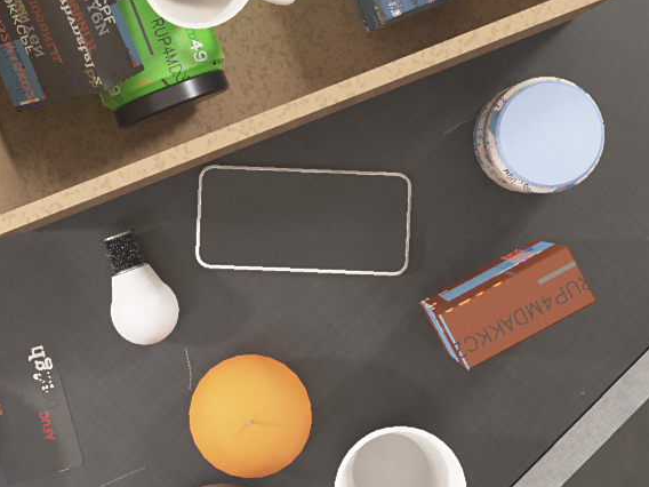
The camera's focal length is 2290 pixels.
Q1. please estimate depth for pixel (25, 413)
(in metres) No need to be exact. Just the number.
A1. 1.6

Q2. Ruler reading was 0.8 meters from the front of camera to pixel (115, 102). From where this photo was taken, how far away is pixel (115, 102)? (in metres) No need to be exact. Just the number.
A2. 0.8

